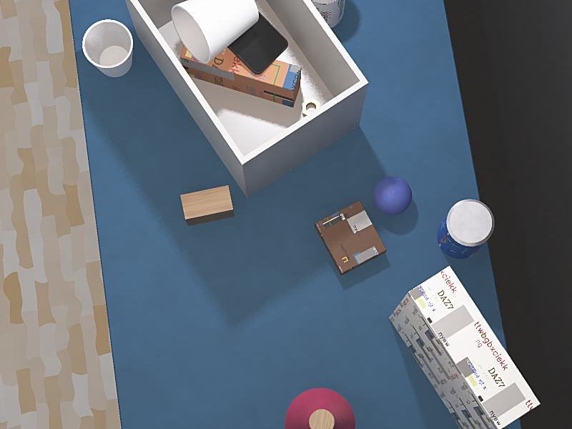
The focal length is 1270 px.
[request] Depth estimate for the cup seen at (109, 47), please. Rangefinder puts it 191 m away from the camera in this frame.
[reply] 191 m can't be right. It looks like about 191 cm.
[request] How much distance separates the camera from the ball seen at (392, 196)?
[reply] Approx. 181 cm.
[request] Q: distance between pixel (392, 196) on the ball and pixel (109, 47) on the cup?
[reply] Approx. 48 cm.
